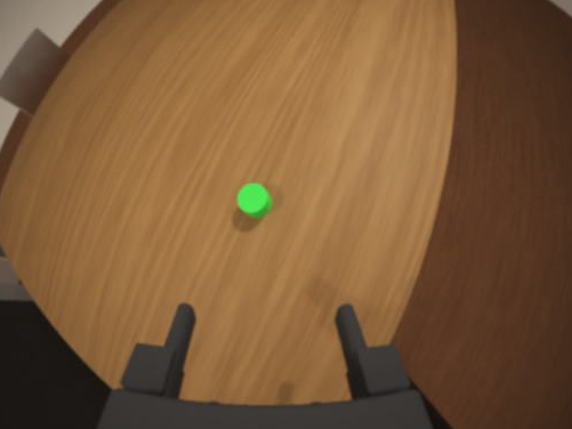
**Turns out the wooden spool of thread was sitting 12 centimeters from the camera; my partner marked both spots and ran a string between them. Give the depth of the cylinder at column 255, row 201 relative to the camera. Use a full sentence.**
The cylinder at column 255, row 201 sits 22.7 centimeters from the camera.

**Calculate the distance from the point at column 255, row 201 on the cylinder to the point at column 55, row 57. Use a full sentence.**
In the real scene, the point at column 255, row 201 on the cylinder and the point at column 55, row 57 are separated by 273.2 centimeters, point to point.

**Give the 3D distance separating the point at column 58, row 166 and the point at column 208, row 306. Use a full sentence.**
The straight-line distance between the point at column 58, row 166 and the point at column 208, row 306 is 37.5 centimeters.

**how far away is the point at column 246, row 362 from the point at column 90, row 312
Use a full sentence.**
The direct distance between the point at column 90, row 312 and the point at column 246, row 362 works out to 21.6 centimeters.

